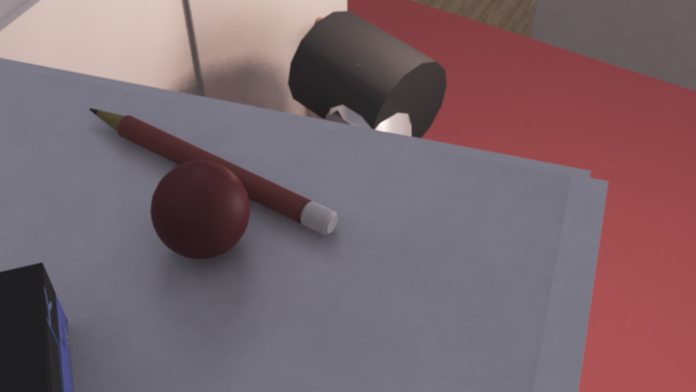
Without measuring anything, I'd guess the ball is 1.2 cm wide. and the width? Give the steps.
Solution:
Distance from the camera ≈ 24.4 cm
Edges: (165, 175), (235, 245)
Size in pixels = √((235 − 165)² + (245 − 175)²) = 99 px
Focal length ≈ 890 px
True size = distance from the camera × size in pixels ÷ focal length = 24.4 × 99 ÷ 890 = 2.7 cm
